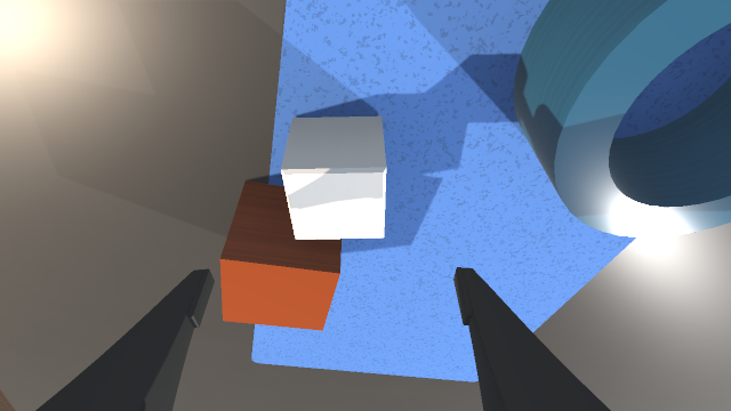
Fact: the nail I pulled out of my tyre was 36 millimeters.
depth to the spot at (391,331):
312 millimeters
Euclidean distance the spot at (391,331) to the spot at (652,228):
203 millimeters
